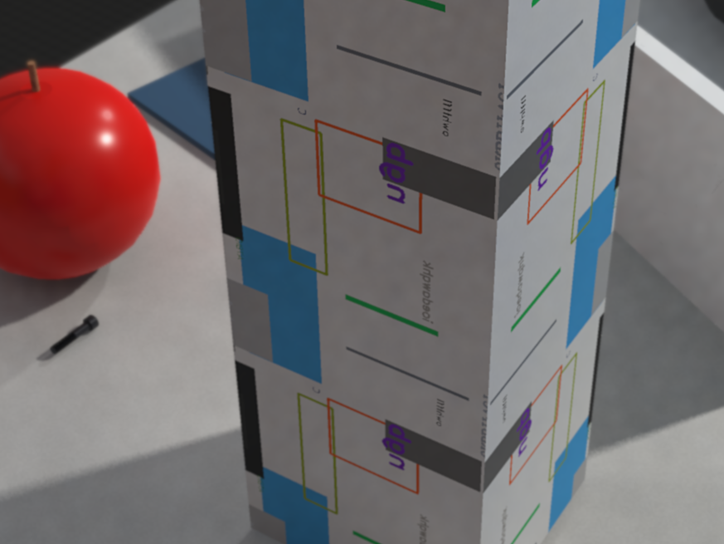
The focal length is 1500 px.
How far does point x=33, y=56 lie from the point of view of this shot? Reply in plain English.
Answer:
Point x=33, y=56 sits 1.946 meters from the camera.
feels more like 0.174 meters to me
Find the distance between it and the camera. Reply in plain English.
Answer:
In camera coordinates, point x=33, y=56 has a depth of 1.946 meters.
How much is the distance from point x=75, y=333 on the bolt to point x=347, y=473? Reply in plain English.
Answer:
A string stretched from point x=75, y=333 on the bolt to point x=347, y=473 would measure 0.137 meters.
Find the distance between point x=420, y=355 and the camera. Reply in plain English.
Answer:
Point x=420, y=355 is at a depth of 0.341 meters.
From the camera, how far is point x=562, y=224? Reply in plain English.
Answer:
The range from the camera to point x=562, y=224 is 0.34 meters.
